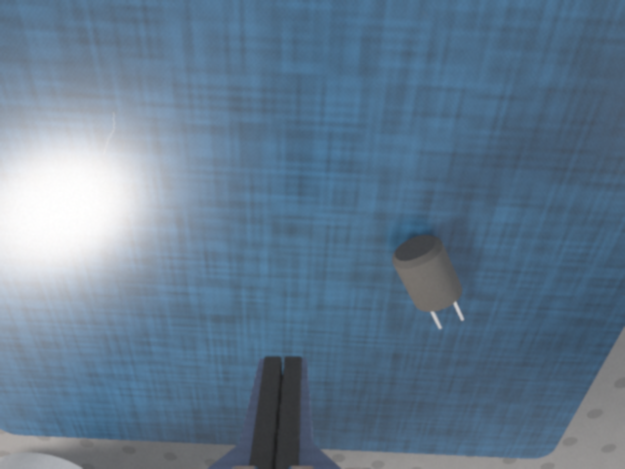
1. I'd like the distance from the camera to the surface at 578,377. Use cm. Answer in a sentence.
Measured from the camera, the surface at 578,377 is 24.4 cm away.
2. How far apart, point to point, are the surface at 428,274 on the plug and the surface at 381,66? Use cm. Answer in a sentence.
A string stretched from the surface at 428,274 on the plug to the surface at 381,66 would measure 9.7 cm.
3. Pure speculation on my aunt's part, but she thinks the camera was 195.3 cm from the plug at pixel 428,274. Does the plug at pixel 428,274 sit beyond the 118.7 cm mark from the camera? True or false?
False.
